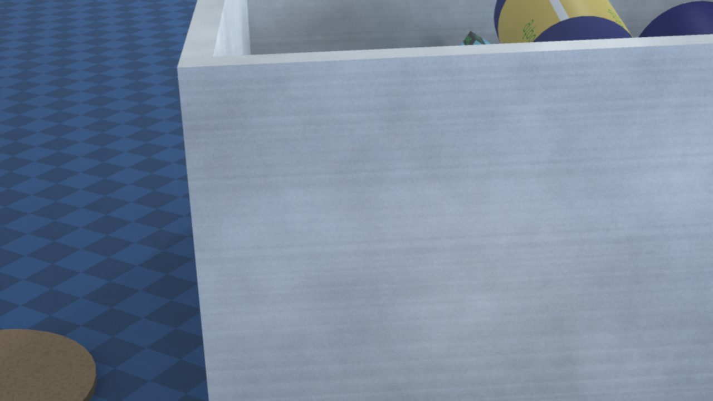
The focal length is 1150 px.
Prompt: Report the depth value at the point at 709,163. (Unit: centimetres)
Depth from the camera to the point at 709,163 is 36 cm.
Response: 36 cm

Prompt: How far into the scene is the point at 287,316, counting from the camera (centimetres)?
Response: 37.3 cm

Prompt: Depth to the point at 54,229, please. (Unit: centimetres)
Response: 59.7 cm

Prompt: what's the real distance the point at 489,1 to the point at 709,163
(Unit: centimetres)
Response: 25.4 cm

